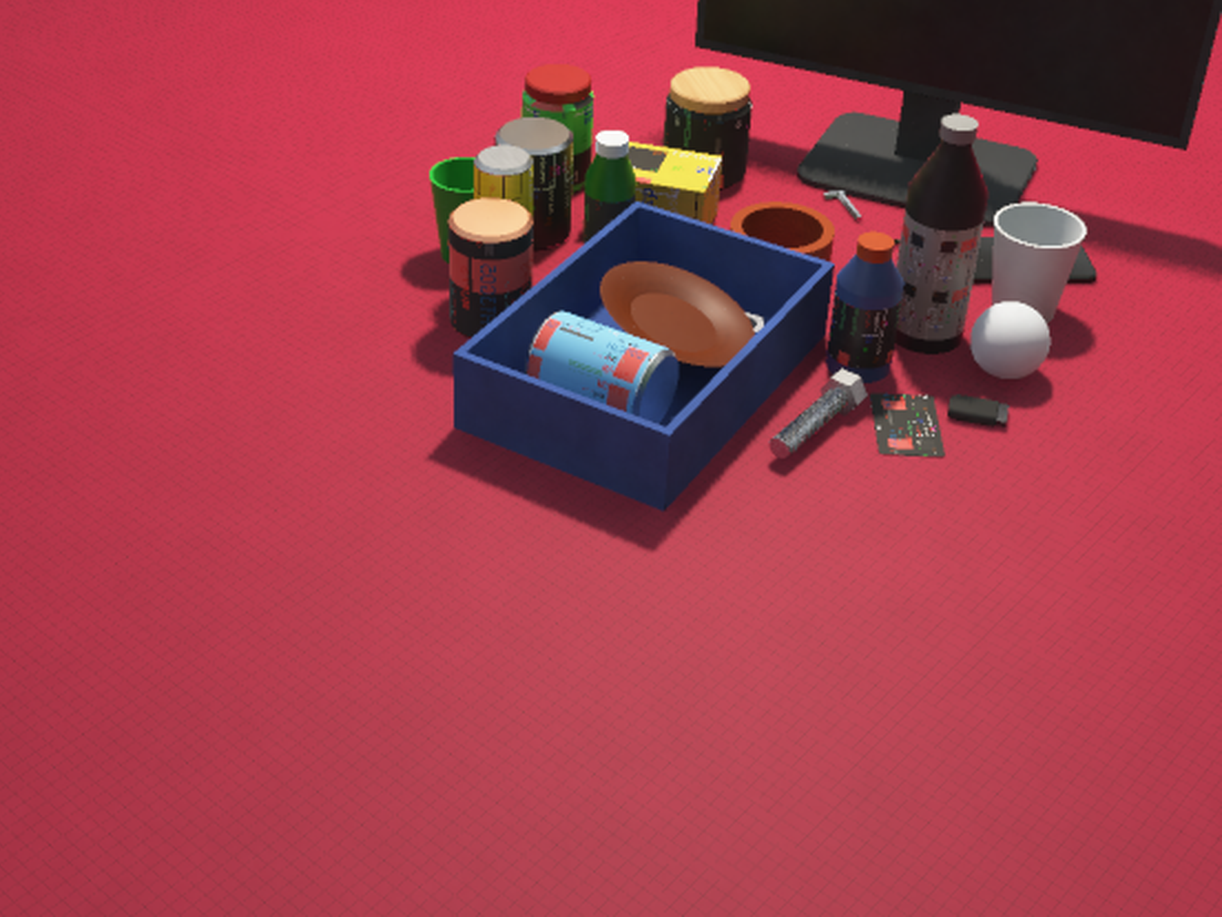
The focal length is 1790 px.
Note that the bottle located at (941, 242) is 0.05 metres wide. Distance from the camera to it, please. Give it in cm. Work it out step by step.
Physical span ≈ 5.0 cm (as stated)
Edge pixels: (903, 227), (979, 241)
Apparent span = √((979 − 903)² + (241 − 227)²) = 77 px
Distance = focal length × physical span ÷ apparent span = 1790 × 5.0 ÷ 77 = 116.2 cm
